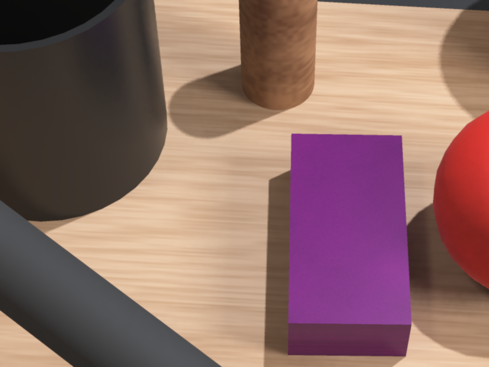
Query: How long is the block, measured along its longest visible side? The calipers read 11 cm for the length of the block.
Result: 11 cm
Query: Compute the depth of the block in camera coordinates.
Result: 57 cm
